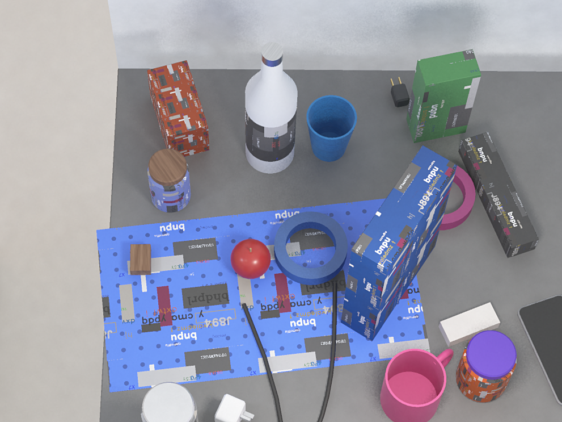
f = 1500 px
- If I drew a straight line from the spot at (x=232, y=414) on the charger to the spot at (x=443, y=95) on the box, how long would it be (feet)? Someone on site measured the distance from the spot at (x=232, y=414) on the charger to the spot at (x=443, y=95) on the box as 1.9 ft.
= 1.9
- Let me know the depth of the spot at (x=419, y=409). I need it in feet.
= 7
